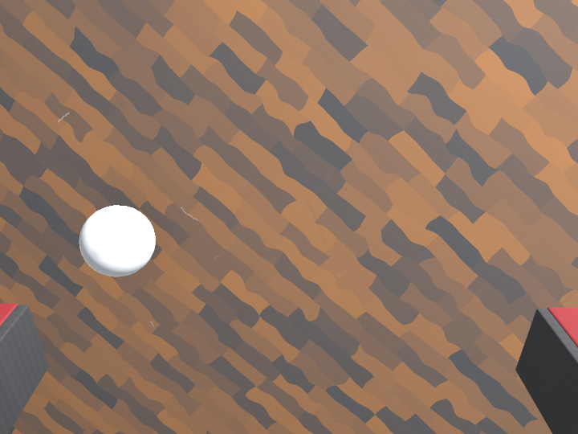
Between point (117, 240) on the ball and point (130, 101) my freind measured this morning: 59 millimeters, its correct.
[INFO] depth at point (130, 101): 186 millimeters
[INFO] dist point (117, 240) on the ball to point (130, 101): 59 millimeters
